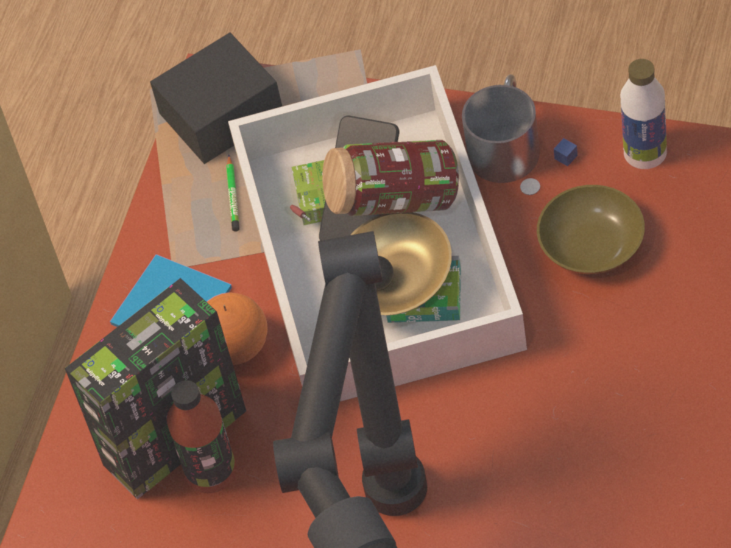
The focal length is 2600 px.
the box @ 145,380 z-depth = 2.81 m
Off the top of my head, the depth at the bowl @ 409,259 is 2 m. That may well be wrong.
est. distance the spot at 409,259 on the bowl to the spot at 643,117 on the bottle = 0.32 m
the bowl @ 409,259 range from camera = 3.03 m
